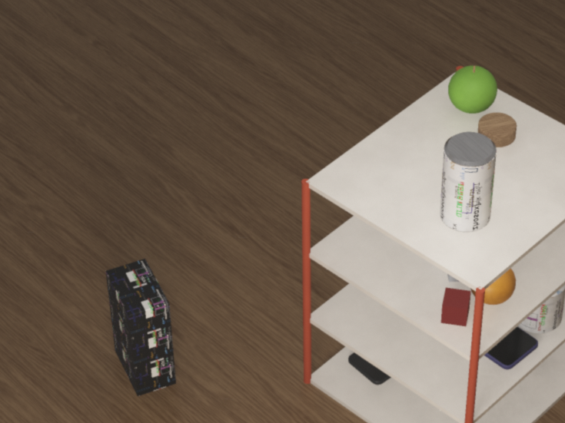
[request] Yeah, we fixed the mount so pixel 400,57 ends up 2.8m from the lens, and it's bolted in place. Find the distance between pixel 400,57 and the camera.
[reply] 2.8m
